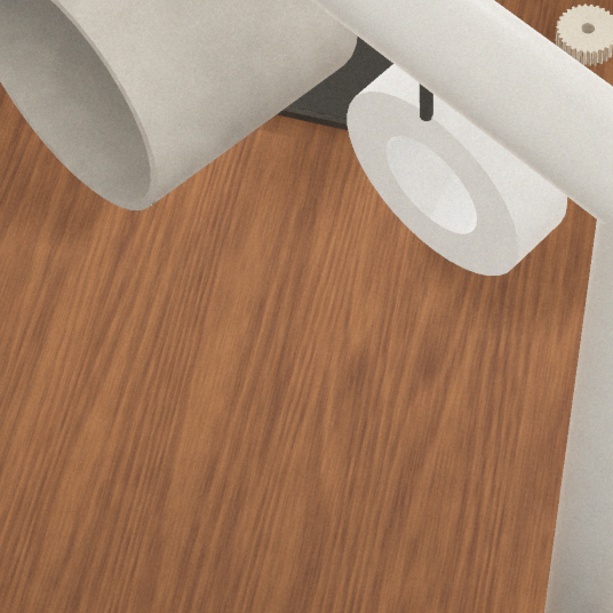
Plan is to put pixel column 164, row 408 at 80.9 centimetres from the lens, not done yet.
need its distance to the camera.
Roughly 85.8 centimetres from the viewpoint.

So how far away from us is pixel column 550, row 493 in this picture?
Roughly 82.6 centimetres from the viewpoint.

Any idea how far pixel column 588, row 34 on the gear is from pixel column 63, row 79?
Around 41.3 centimetres, point to point.

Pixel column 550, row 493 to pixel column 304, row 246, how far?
Somewhere around 16.8 centimetres.

